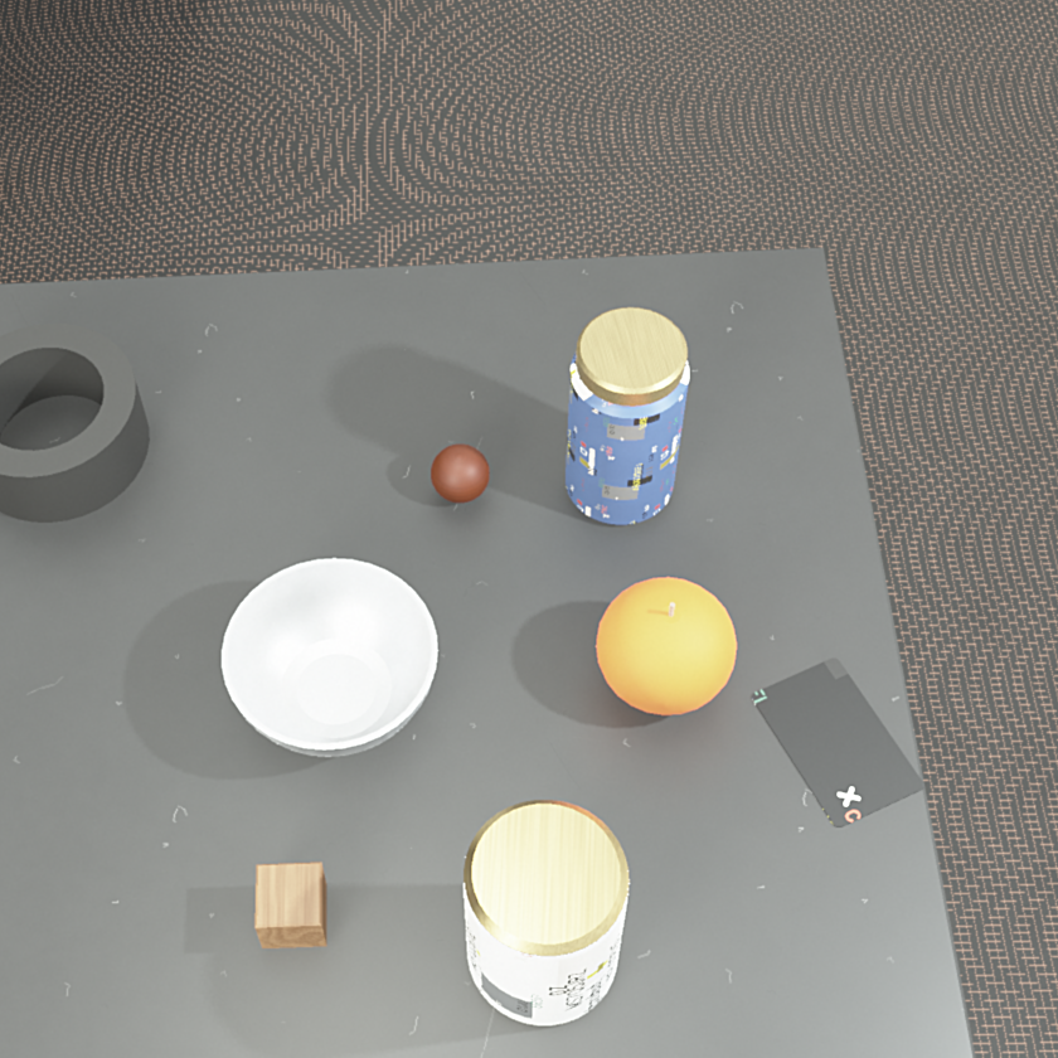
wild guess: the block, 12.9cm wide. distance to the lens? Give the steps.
Physical size ≈ 3.5 cm
Endpoints: (256, 904), (326, 904)
Apparent size = 326 − 256 = 70 px
Focal length ≈ 1730 px
Distance = focal length × physical size ÷ apparent size = 1730 × 3.5 ÷ 70 = 86.5 cm
